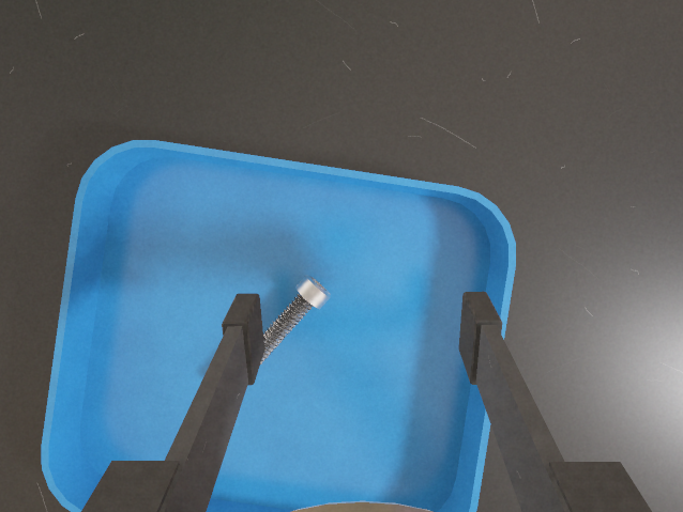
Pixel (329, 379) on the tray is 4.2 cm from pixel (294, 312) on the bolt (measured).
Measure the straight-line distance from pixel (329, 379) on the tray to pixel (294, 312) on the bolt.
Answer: 4.2 cm
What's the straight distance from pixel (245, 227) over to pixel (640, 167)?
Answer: approximately 20.7 cm
